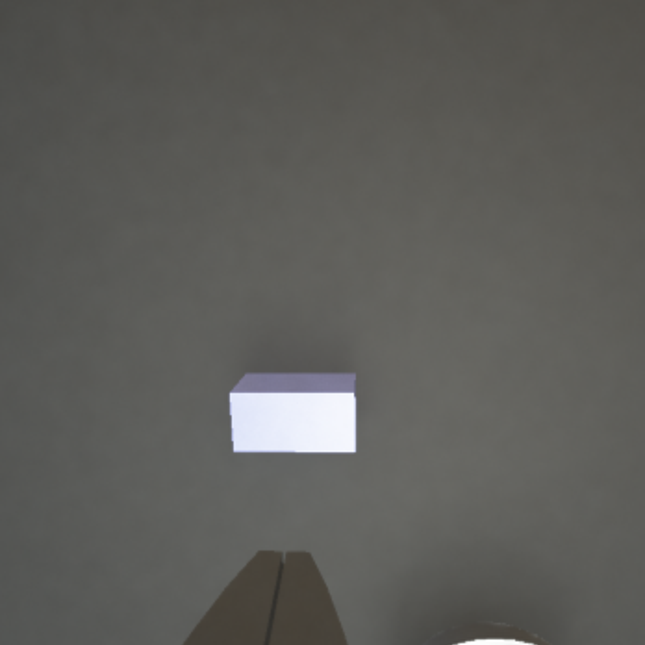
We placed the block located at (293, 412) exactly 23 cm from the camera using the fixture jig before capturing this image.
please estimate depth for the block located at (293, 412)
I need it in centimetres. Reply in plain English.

It's 23 cm, as stated.

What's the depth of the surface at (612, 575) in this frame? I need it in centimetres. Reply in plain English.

That's 27 cm.

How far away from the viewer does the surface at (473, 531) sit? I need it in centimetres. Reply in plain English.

That's 27 cm.

